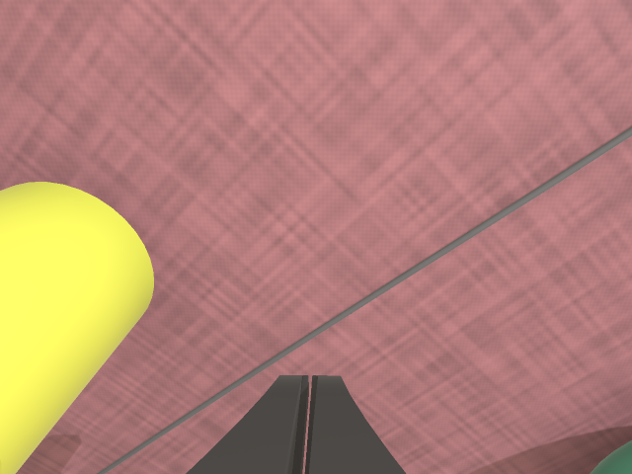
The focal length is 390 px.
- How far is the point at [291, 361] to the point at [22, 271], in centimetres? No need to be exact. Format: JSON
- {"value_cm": 13}
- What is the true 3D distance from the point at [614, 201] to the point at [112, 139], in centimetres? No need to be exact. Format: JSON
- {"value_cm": 21}
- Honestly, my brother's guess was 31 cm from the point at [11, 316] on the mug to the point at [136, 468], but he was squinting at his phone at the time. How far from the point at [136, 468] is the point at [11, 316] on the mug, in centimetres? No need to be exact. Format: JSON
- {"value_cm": 18}
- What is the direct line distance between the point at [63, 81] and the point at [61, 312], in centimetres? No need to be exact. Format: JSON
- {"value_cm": 9}
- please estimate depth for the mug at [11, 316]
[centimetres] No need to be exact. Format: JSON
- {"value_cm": 12}
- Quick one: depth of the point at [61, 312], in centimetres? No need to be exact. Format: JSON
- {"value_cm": 13}
